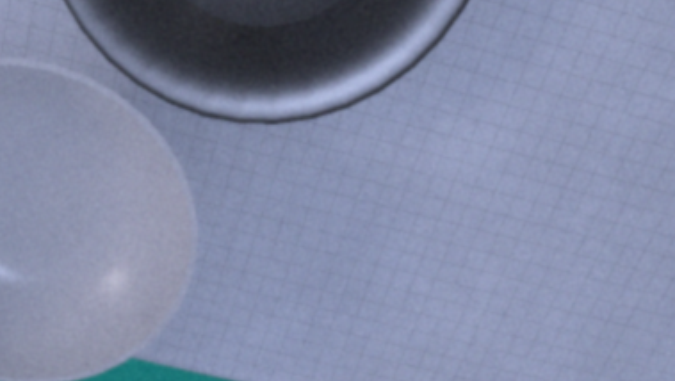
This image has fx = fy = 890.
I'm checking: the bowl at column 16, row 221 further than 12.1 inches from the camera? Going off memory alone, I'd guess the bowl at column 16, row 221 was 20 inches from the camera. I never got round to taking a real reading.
Yes.
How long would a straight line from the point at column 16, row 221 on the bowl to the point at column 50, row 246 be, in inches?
0.8 inches
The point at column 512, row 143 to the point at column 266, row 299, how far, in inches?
About 5.5 inches.
